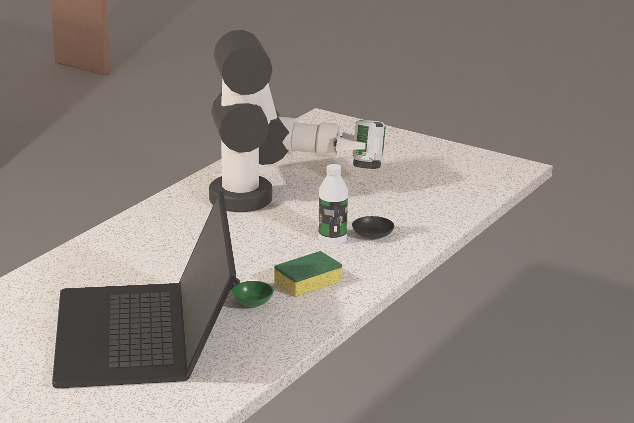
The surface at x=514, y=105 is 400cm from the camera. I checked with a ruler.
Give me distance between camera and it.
400cm
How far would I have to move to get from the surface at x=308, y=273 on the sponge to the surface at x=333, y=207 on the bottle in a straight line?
around 15cm
